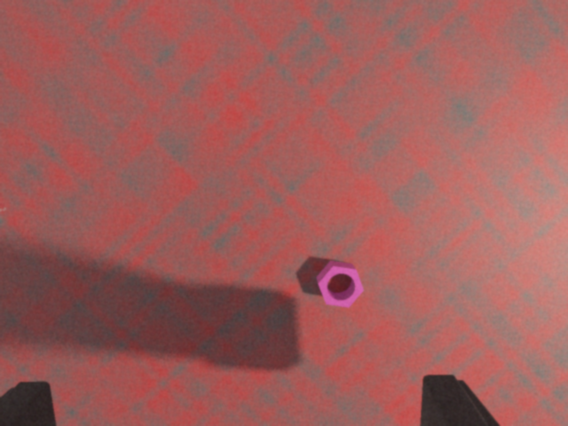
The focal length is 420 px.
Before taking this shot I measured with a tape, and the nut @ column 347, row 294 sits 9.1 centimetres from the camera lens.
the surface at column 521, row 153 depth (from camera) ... 8.9 centimetres
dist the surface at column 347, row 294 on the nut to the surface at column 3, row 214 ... 7.5 centimetres
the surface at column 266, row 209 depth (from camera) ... 9 centimetres
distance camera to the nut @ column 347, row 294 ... 9.1 centimetres
